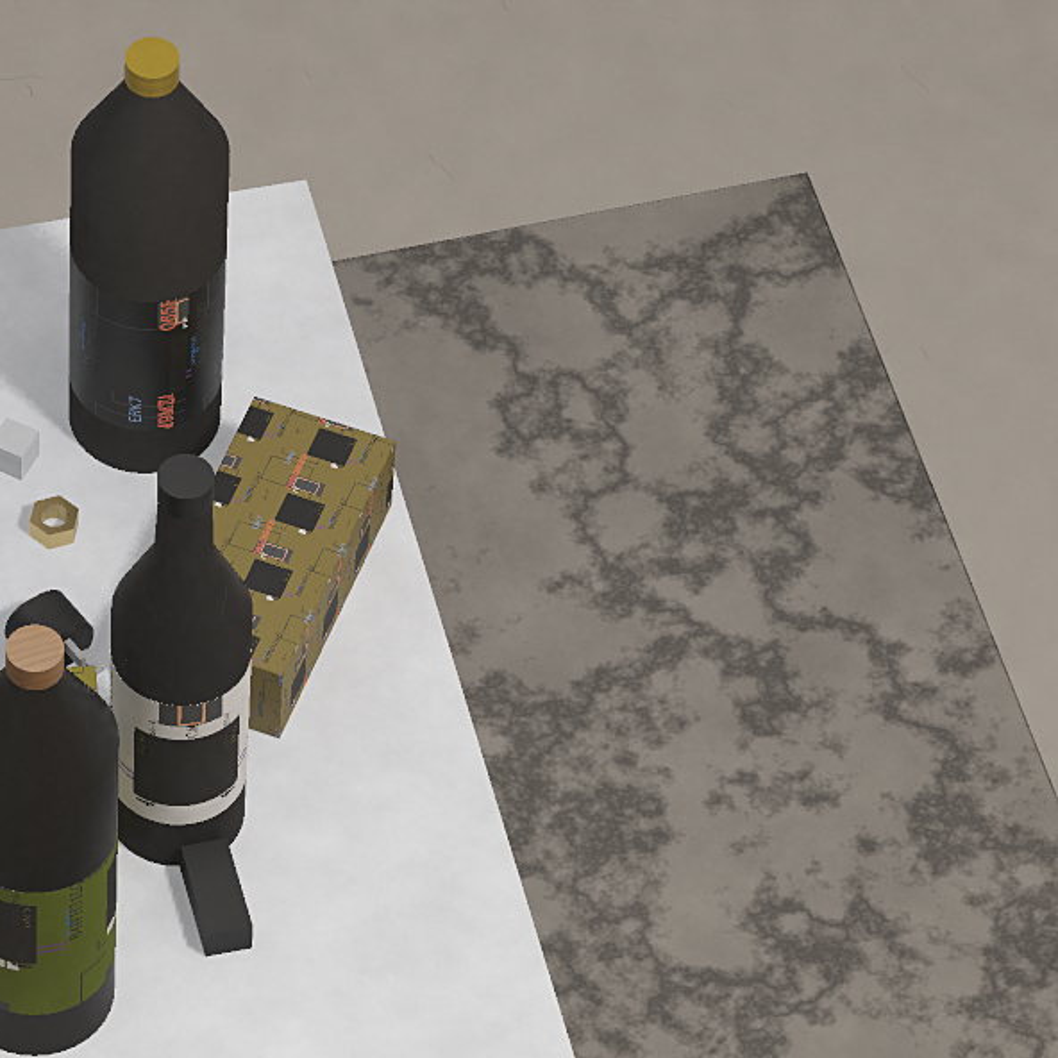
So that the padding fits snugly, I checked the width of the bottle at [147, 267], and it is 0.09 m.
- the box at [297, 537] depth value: 4.26 m
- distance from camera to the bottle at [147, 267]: 4.21 m
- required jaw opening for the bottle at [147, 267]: 0.09 m
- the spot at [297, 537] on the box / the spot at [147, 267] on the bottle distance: 0.18 m
